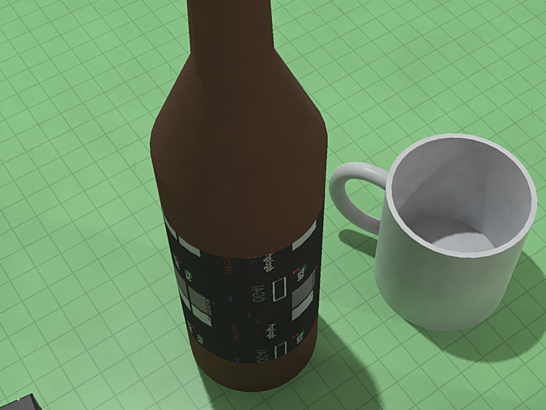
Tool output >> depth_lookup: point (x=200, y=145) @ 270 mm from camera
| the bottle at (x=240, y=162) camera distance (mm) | 270 |
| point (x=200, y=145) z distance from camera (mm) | 270 |
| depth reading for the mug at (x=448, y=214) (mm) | 440 |
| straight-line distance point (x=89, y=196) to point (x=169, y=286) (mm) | 67 |
